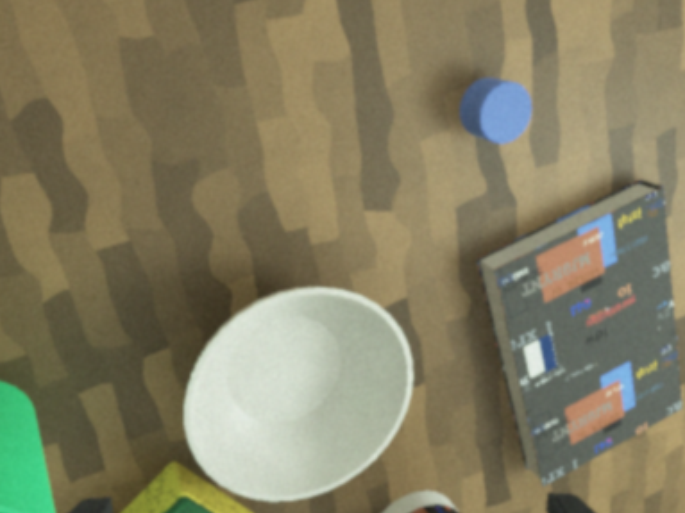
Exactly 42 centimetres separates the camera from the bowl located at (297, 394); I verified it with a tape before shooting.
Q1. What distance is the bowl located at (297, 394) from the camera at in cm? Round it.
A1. 42 centimetres

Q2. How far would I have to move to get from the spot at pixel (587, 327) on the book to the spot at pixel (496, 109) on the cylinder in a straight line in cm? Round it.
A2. Roughly 16 centimetres

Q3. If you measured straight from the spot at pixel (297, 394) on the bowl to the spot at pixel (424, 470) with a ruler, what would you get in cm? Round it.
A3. Roughly 12 centimetres

